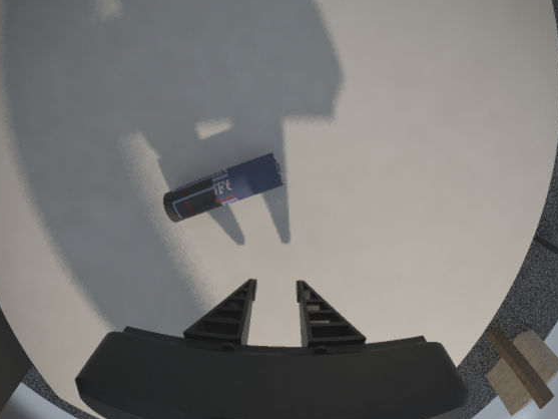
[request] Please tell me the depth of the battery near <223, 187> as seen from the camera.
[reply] about 120 mm
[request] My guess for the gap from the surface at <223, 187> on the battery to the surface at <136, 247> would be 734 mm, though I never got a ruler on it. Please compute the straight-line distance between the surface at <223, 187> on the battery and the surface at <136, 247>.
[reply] about 85 mm
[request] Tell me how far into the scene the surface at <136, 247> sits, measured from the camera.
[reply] about 149 mm
